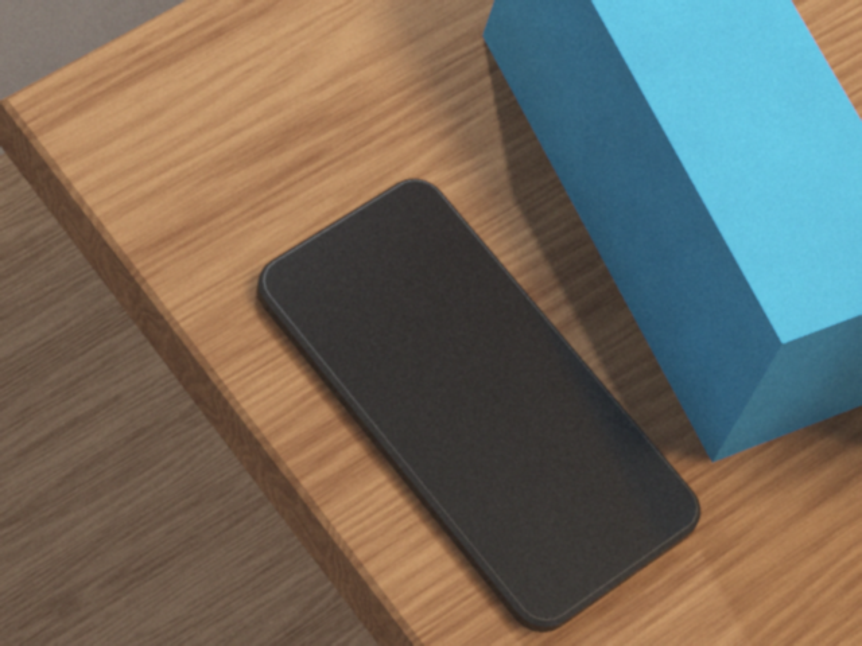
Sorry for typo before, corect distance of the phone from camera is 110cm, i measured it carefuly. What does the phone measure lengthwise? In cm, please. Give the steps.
Distance = 110.0 cm (as stated)
Edge pixels: (334, 221), (624, 580)
Span in the image = √((624 − 334)² + (580 − 221)²) = 461 px
Focal length ≈ 3090 px
Real span = distance × span in the image / focal length = 110.0 × 461 / 3090 = 16.4 cm
